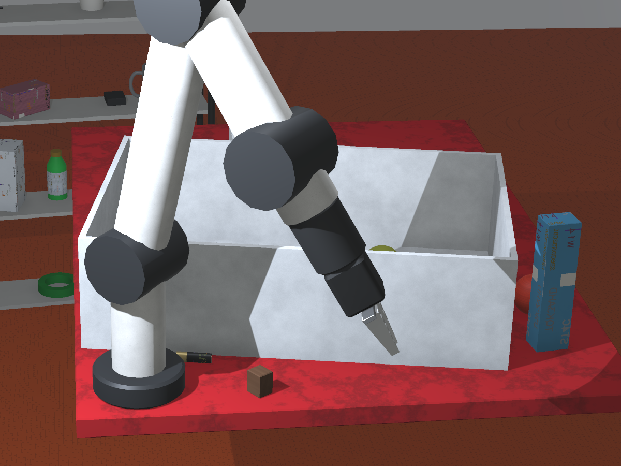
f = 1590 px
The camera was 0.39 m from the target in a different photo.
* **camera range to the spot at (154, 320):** 2.1 m.
